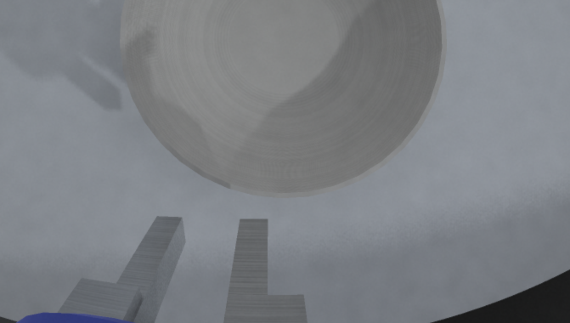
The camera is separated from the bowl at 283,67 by 18 centimeters.
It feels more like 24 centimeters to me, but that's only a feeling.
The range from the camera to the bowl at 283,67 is 18 centimeters.
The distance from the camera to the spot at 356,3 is 17 centimeters.
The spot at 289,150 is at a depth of 18 centimeters.
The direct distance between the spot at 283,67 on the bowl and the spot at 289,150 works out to 5 centimeters.
